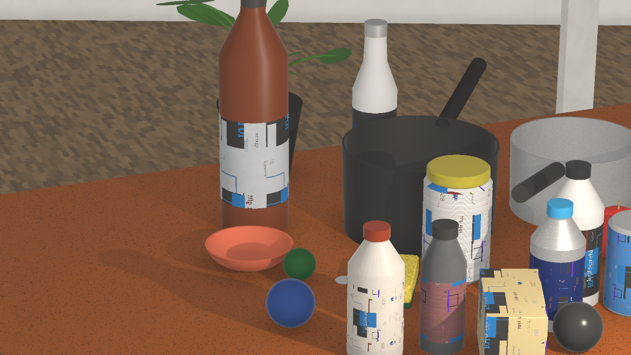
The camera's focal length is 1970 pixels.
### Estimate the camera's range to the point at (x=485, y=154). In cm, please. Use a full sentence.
The camera sees the point at (x=485, y=154) at a depth of 254 centimeters.

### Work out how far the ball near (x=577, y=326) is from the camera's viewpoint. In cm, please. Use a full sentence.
The ball near (x=577, y=326) is at a depth of 218 centimeters.

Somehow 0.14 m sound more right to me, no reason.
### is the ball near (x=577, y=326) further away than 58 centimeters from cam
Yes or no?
yes

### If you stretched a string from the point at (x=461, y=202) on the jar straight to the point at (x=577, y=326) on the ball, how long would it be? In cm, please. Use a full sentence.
A straight line from the point at (x=461, y=202) on the jar to the point at (x=577, y=326) on the ball would be 23 centimeters long.

